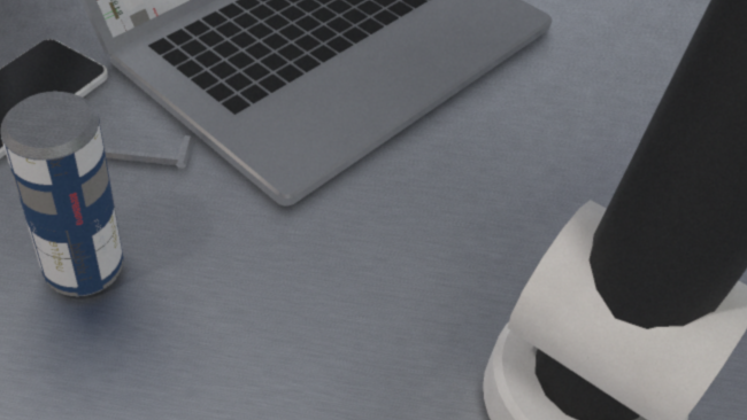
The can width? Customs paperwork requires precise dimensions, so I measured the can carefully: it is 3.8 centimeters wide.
3.8 centimeters.
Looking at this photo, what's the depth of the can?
34.7 centimeters.
